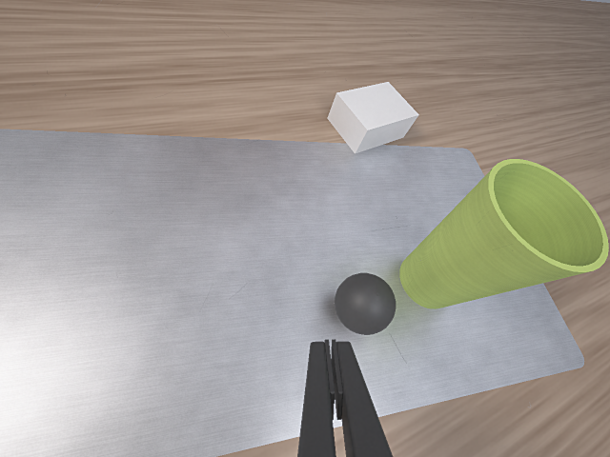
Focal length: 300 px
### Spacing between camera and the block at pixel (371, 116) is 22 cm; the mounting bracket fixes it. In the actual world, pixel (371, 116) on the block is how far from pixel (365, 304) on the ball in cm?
14.3 centimetres

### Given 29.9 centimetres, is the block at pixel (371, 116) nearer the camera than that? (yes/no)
yes

